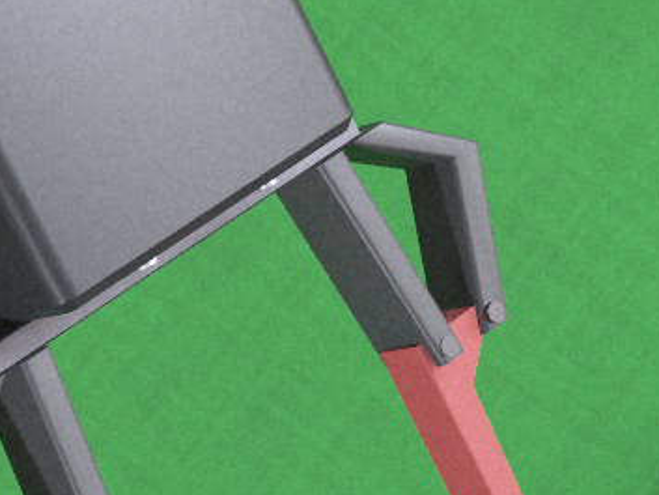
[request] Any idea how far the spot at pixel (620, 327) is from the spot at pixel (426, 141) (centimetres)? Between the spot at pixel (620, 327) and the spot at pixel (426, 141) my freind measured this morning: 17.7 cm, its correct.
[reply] I get 17.7 cm.
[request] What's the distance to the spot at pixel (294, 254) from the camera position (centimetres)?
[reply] 75.9 cm from the camera.
